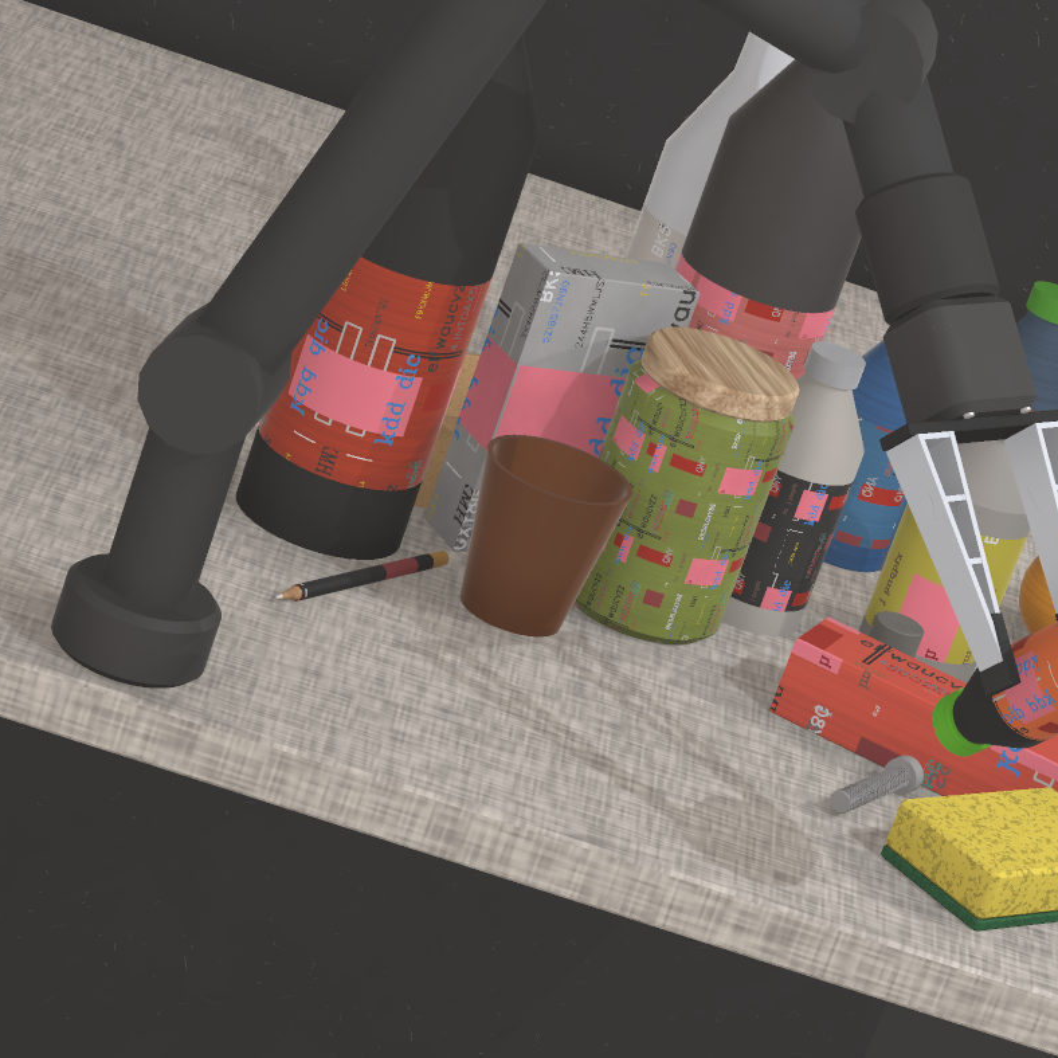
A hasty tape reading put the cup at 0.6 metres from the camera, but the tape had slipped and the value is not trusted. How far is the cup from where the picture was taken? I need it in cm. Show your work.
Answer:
Actual span ≈ 6.6 cm
Edges: (476, 507), (594, 566)
Span in pixels = √((594 - 476)² + (566 - 507)²) = 132 px
Focal length ≈ 4510 px
Distance = focal length · actual span / span in pixels = 4510 · 6.6 / 132 = 225.5 cm
